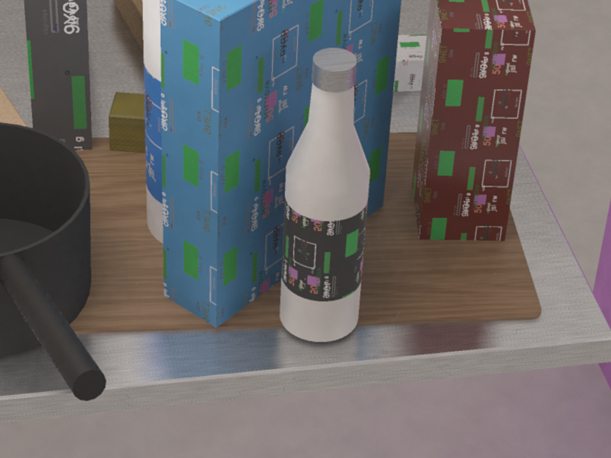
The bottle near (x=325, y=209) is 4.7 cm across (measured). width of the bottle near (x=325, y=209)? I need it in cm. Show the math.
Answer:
Physical size ≈ 4.7 cm (from the question)
Answer: 4.7 cm
